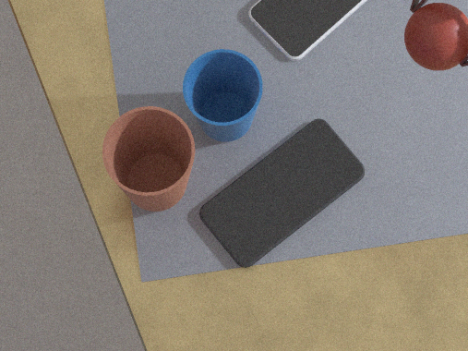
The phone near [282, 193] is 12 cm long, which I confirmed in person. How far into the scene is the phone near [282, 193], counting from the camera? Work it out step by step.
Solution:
Actual size = 12.0 cm (as stated)
Opposite edges: (219, 241), (344, 143)
Size in the image = √((344 − 219)² + (241 − 143)²) = 159 px
Focal length ≈ 2150 px
Depth = focal length × actual size ÷ size in the image = 2150 × 12.0 ÷ 159 = 162.3 cm
